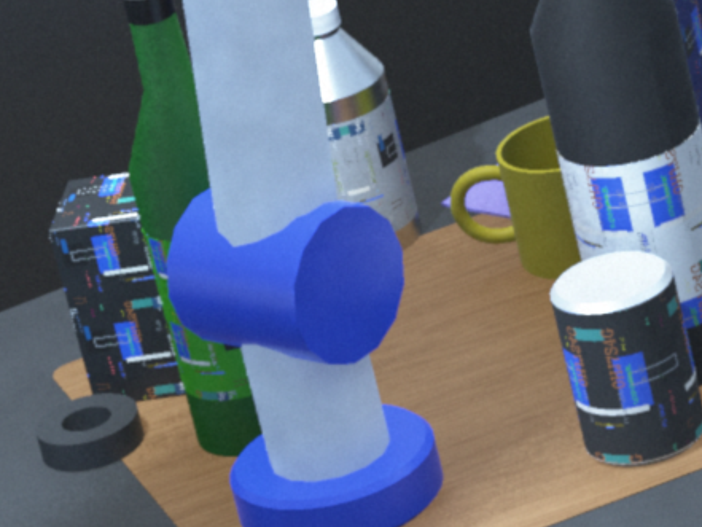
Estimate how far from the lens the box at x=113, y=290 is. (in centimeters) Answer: ~393 cm
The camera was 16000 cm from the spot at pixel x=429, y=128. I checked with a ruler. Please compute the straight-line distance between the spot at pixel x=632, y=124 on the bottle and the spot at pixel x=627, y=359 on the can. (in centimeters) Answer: ~14 cm
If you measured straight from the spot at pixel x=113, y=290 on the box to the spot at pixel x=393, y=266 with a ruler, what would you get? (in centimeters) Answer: ~28 cm
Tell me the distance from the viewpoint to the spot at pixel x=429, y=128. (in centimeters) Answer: About 447 cm, going by the photo. Is 16000 cm a typo?
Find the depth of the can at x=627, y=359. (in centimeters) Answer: ~370 cm
